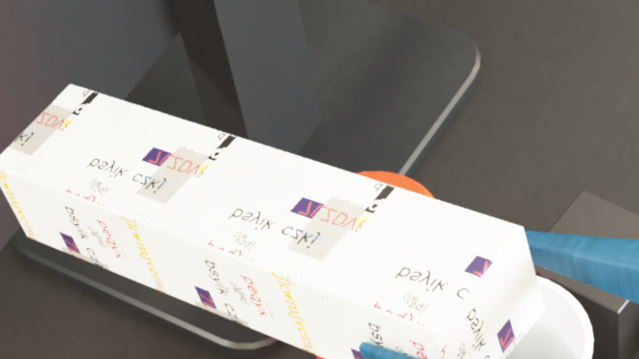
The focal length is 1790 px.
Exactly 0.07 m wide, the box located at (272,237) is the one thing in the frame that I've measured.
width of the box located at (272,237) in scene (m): 0.07
